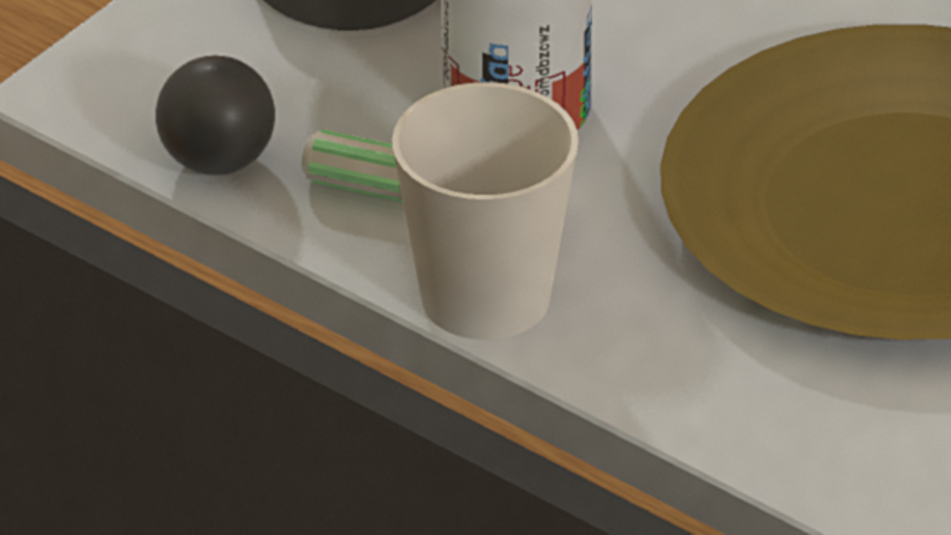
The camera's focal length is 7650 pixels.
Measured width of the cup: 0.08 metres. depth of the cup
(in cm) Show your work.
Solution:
Physical span = 8.0 cm (as stated)
Endpoints: (401, 195), (563, 225)
Span in pixels = sqrt((563 - 401)^2 + (225 - 195)^2) = 165 px
Distance from the camera = focal length * physical span / span in pixels = 7650 * 8.0 / 165 = 370.9 cm
